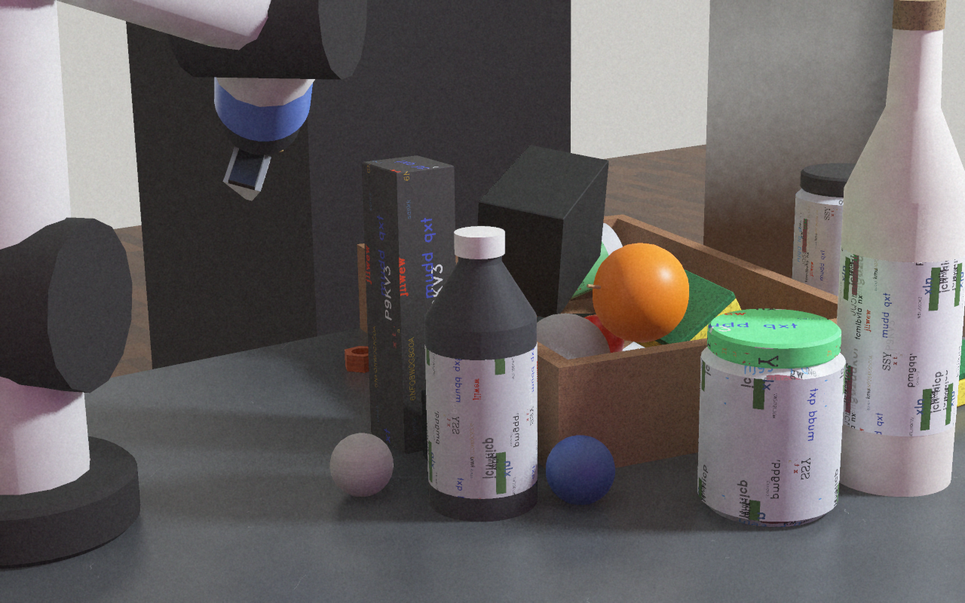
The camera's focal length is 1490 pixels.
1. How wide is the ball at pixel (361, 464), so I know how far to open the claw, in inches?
Probably around 1.5 inches.
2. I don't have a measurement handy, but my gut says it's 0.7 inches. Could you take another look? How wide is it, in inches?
Maybe 1.5 inches.
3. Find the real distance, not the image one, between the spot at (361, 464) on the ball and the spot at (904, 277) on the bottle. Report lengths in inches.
It's about 13.6 inches.
